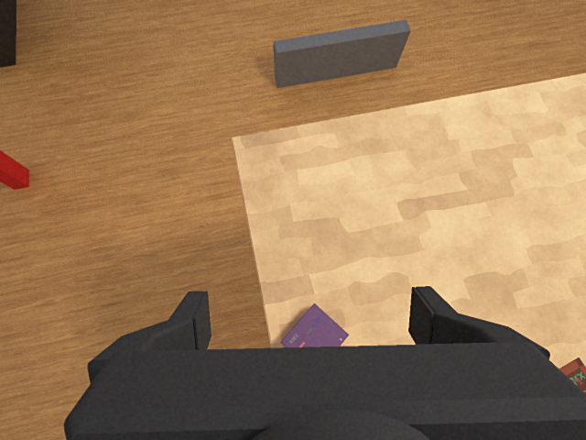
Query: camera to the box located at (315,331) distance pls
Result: 45.1cm.
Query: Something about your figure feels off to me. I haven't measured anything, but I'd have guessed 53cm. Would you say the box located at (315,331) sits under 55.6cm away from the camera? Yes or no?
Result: Yes.
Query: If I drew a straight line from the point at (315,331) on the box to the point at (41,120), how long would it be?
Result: 161.2cm.
